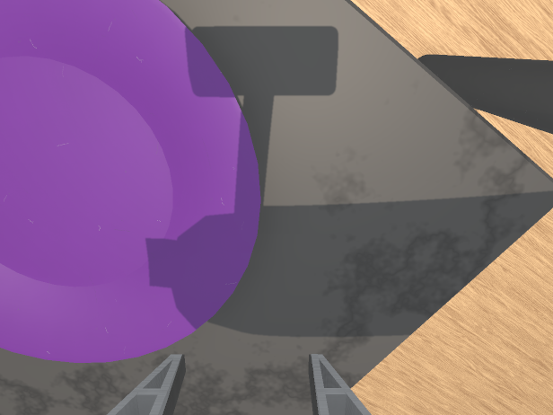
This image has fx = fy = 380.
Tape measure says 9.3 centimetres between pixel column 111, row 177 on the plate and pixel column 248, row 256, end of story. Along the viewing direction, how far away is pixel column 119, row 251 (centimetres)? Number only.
24.6

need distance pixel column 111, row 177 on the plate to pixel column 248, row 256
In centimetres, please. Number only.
9.3

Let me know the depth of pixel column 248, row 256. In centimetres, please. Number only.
23

